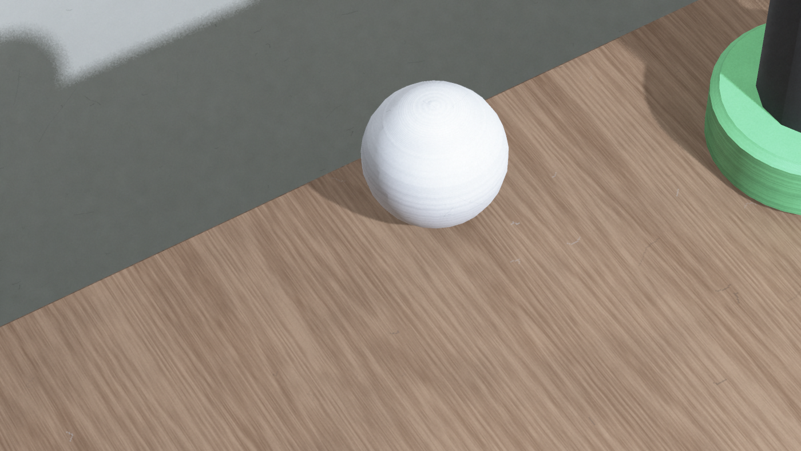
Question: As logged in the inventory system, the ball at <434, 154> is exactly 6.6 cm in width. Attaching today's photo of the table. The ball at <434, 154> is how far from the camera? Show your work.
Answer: Actual size: about 6.6 cm, as given
Edges: (361, 154), (507, 154)
Size in pixels = 507 - 361 = 146 px
Focal length: about 2160 px
Depth = focal length * actual size / size in pixels = 2160 * 6.6 / 146 = 97.6 cm
